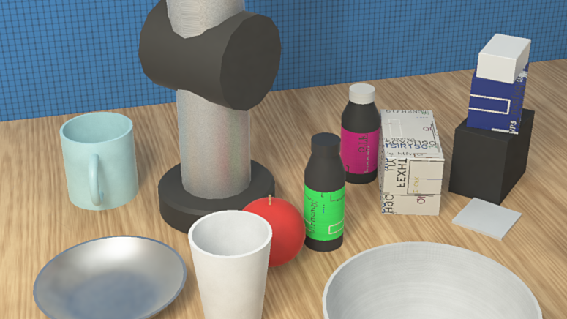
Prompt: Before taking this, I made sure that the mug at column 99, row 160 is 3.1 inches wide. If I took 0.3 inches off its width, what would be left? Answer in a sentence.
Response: That comes to 2.8 inches.

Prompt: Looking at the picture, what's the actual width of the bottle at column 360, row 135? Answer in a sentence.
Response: For the bottle at column 360, row 135, the width is 1.8 inches.

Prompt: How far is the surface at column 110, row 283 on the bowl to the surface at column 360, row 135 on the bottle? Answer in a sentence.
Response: The 3D distance between the surface at column 110, row 283 on the bowl and the surface at column 360, row 135 on the bottle comes to 13.1 inches.

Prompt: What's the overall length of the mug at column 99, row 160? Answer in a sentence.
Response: The overall length of the mug at column 99, row 160 works out to 4.6 inches.

